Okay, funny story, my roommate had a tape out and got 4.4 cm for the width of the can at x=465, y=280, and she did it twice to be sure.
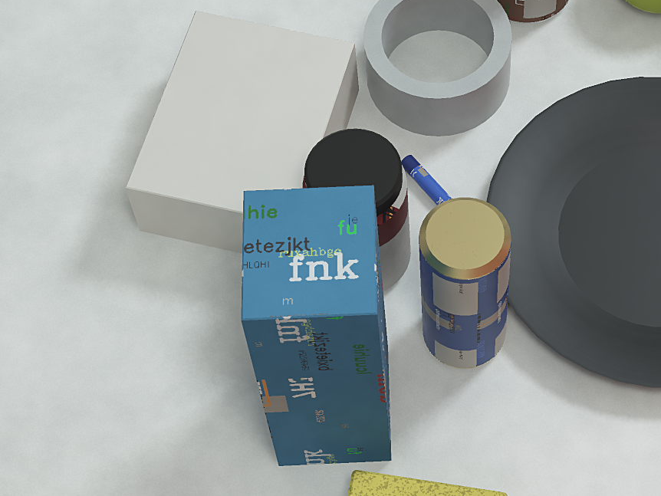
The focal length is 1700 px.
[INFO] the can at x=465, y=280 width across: 4.4 cm
